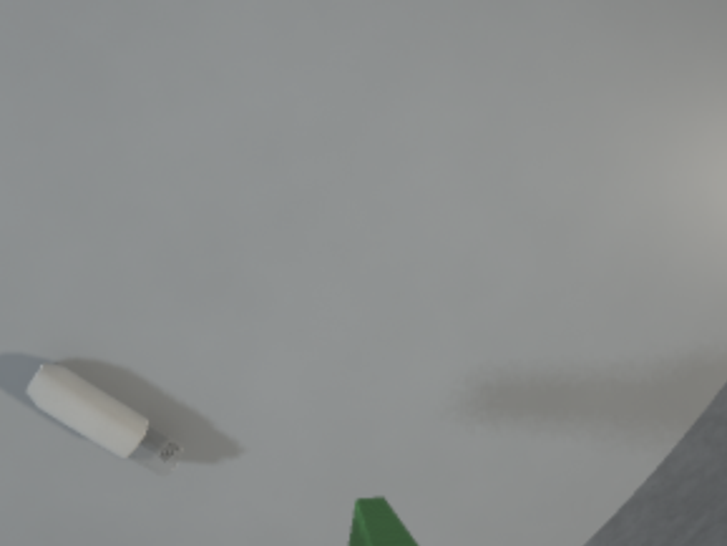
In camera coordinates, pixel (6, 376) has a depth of 186 mm.
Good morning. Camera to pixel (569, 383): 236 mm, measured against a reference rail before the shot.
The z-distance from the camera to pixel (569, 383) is 236 mm.
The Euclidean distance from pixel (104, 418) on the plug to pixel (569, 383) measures 164 mm.
